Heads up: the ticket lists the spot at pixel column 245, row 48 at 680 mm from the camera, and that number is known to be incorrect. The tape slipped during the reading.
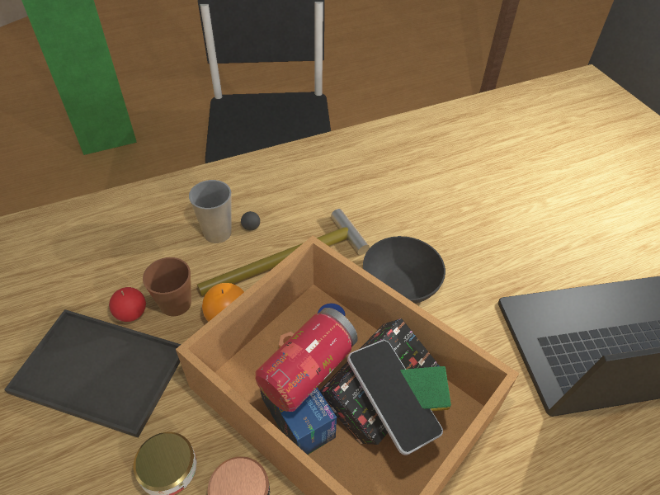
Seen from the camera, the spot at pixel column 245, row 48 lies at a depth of 2007 mm.
